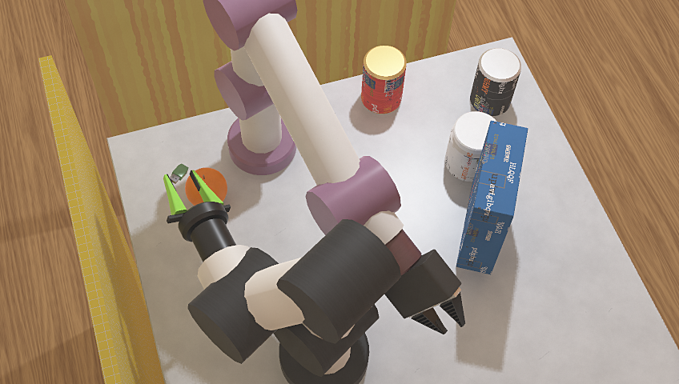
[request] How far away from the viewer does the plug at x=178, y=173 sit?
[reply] 51.9 in.
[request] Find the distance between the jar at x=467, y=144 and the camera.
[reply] 58.9 in.
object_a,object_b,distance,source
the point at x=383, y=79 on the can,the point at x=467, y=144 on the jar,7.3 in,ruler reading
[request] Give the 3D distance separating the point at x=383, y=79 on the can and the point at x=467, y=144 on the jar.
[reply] 7.3 in.
